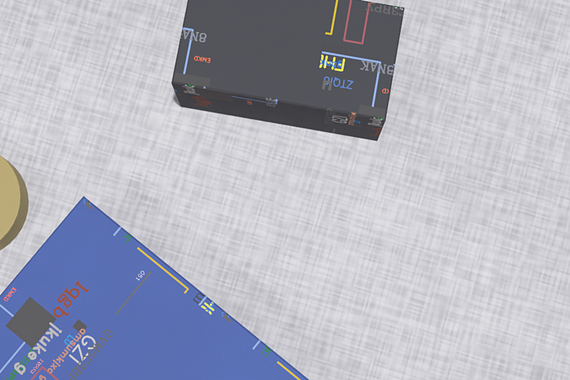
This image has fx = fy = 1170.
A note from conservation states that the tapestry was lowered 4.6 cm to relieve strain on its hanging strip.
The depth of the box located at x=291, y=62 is 54.7 cm.
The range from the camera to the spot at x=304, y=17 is 55.1 cm.
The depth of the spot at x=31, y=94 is 59.8 cm.
